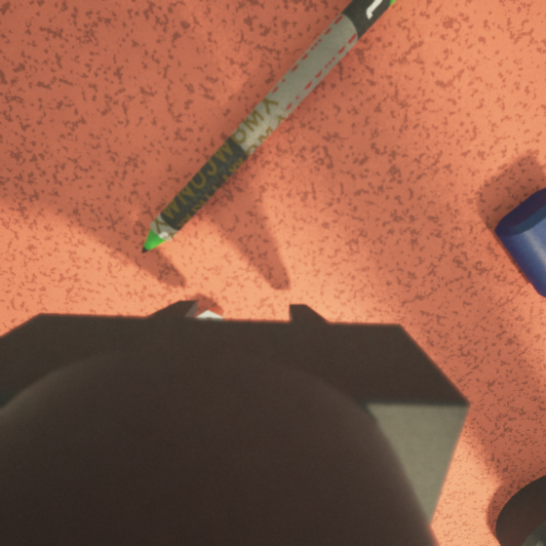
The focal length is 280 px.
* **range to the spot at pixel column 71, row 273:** 13.1cm
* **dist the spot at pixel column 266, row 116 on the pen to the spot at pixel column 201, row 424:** 10.6cm
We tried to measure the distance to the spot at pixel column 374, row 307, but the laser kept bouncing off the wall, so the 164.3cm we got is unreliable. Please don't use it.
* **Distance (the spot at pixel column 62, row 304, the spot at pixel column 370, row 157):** 15.6cm
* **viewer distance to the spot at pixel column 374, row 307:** 13.8cm
